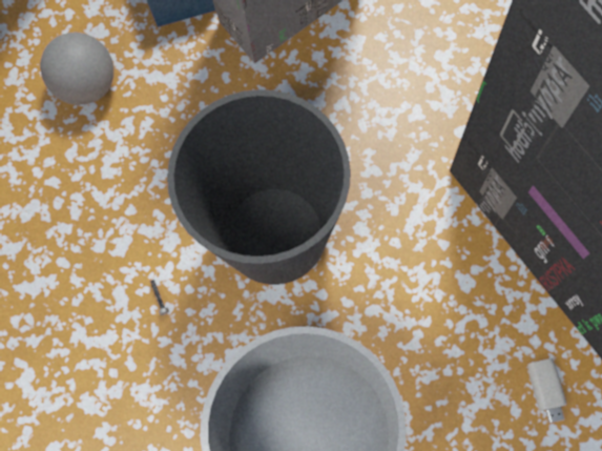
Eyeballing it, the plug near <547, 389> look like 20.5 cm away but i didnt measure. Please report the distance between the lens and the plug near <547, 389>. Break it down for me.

Physical size ~ 3.1 cm
Edges: (540, 362), (556, 420)
Size in the image = sqrt((556 - 540)**2 + (420 - 362)**2) = 60 px
Focal length ~ 840 px
Distance from the camera = focal length * physical size / size in the image = 840 * 3.1 / 60 = 43.4 cm
